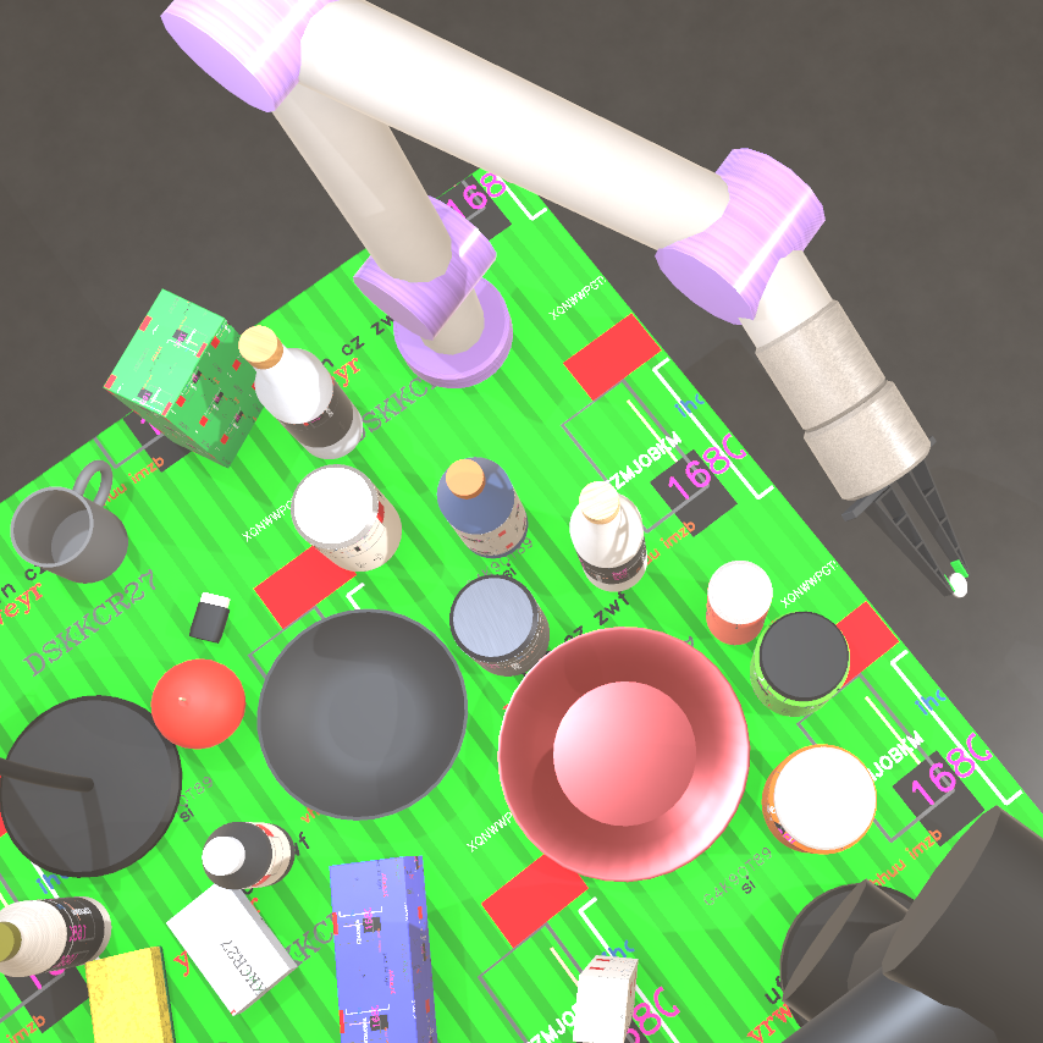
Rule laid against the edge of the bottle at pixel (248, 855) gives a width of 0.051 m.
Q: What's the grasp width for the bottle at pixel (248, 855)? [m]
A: 0.051
